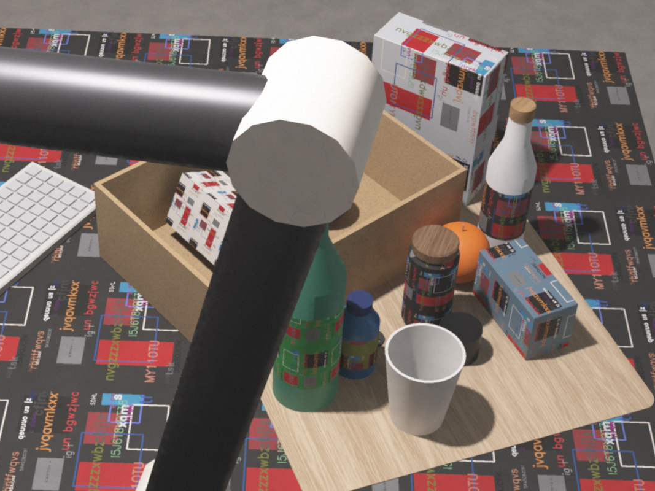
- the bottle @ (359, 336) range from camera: 62 in
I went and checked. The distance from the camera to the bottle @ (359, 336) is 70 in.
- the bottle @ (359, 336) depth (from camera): 70 in
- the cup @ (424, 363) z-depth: 70 in
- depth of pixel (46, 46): 93 in
